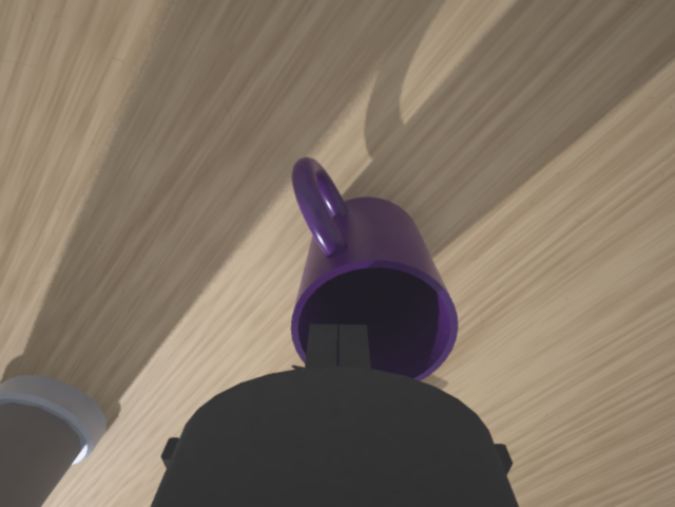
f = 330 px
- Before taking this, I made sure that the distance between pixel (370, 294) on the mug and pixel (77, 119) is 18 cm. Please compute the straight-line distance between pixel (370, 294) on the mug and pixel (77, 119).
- 18 cm
